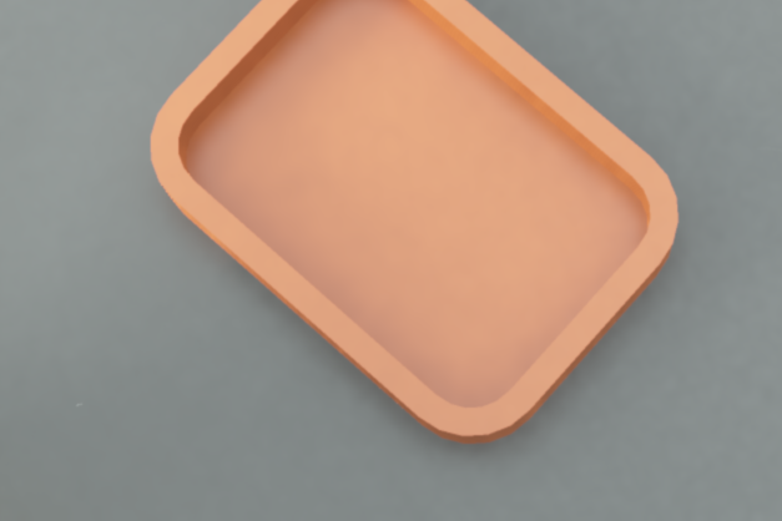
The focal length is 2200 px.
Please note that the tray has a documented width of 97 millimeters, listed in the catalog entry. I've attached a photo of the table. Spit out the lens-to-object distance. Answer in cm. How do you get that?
Physical size: about 9.7 cm, as given
Endpoints: (237, 26), (595, 343)
Size in pixels = sqrt((595 - 237)^2 + (343 - 26)^2) = 478 px
Distance = focal length * physical size / size in pixels = 2200 * 9.7 / 478 = 44.6 cm
